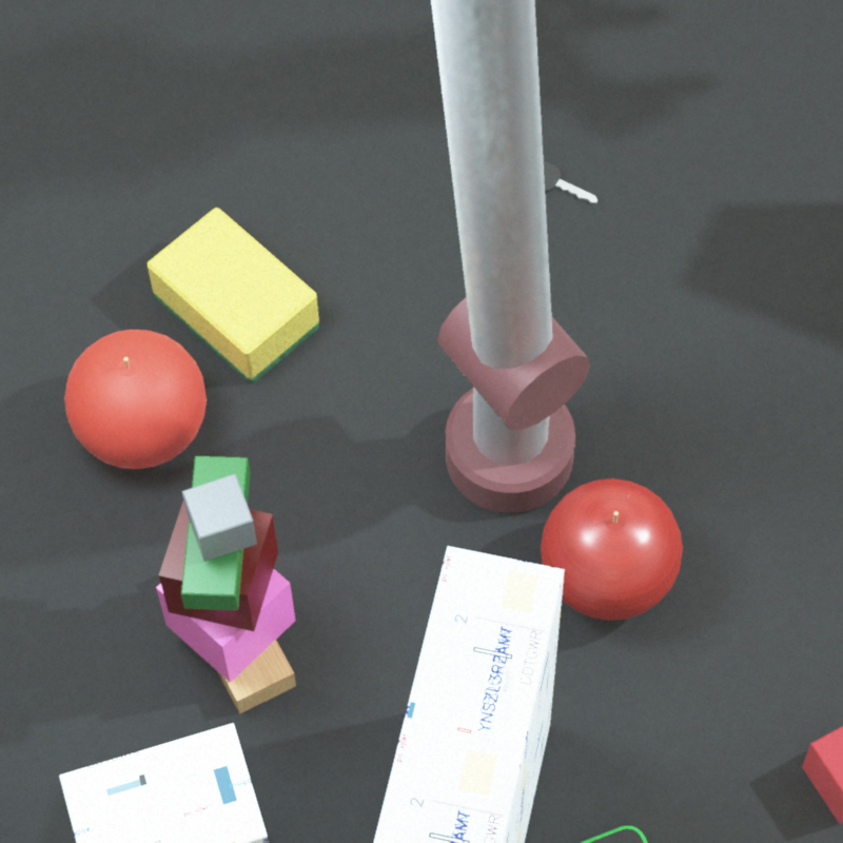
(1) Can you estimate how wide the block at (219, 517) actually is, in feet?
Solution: 0.1 feet
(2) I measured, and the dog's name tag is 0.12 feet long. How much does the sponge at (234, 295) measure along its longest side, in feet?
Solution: 0.3 feet
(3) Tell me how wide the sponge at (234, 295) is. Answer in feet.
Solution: 0.2 feet
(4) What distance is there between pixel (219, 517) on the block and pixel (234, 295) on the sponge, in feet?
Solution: 0.8 feet
